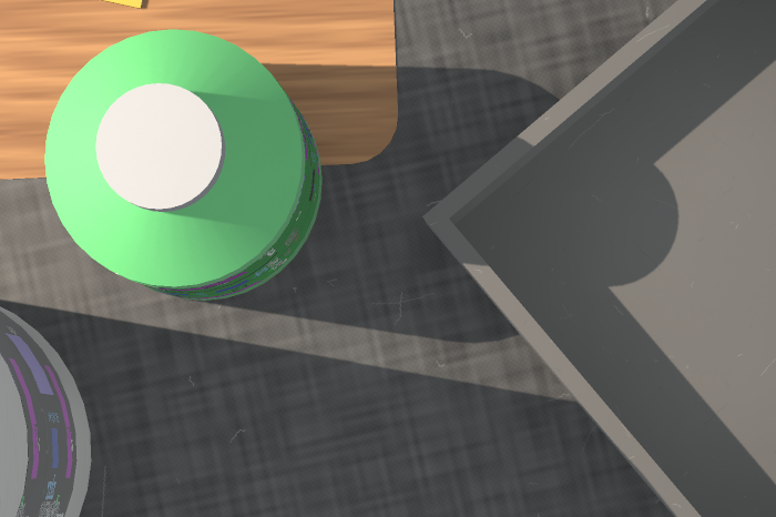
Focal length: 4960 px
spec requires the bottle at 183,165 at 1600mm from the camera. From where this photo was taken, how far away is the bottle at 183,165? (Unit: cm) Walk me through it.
True size ≈ 6.2 cm
Edge pixels: (128, 278), (242, 50)
Apparent size = √((242 - 128)² + (278 - 50)²) = 255 px
Depth = focal length × true size / apparent size = 4960 × 6.2 / 255 = 120.6 cm
